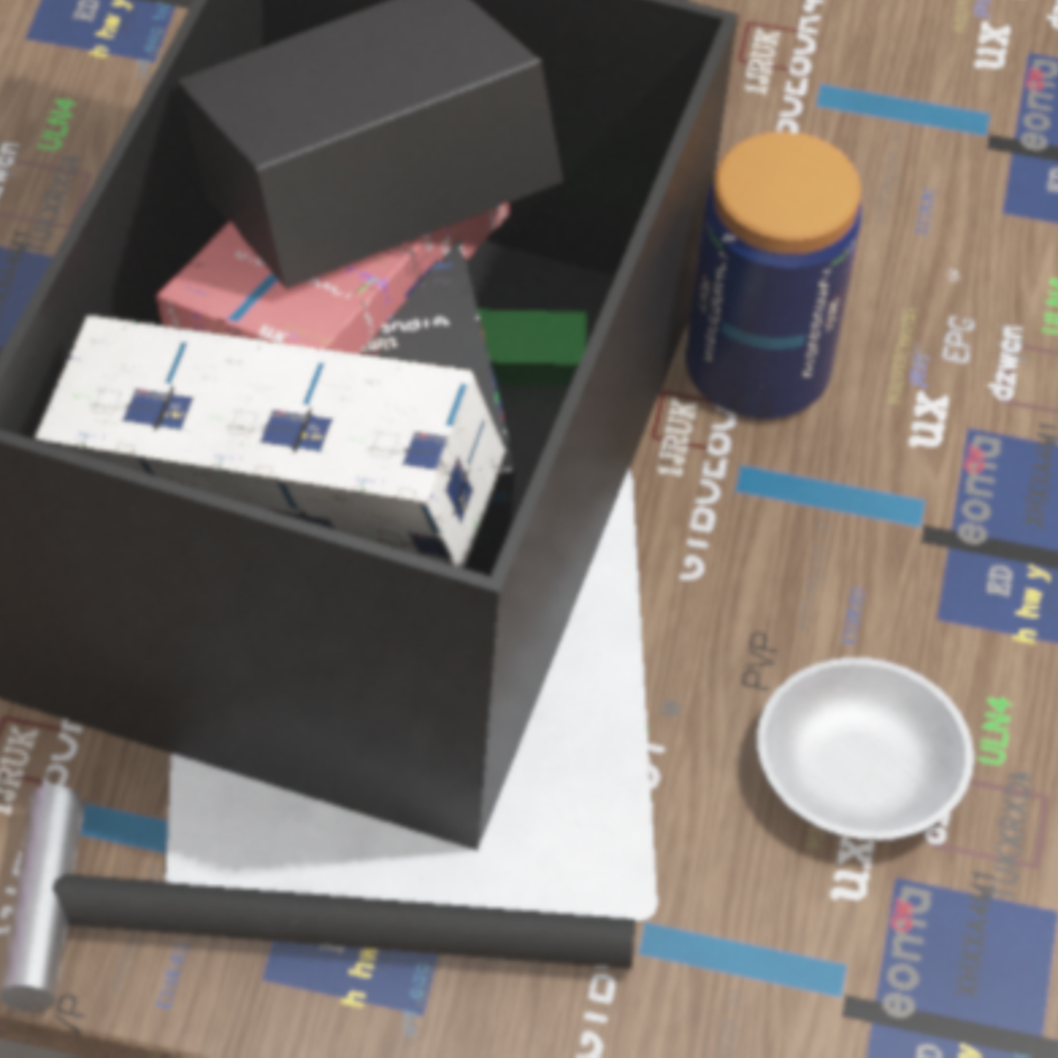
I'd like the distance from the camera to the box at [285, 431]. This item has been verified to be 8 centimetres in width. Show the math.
Actual span ~ 8.0 cm (your figure)
Endpoints: (252, 505), (299, 347)
Span in the image = sqrt((299 - 252)**2 + (505 - 347)**2) = 165 px
Focal length ~ 3560 px
Depth = focal length * actual span / span in the image = 3560 * 8.0 / 165 = 172.6 cm
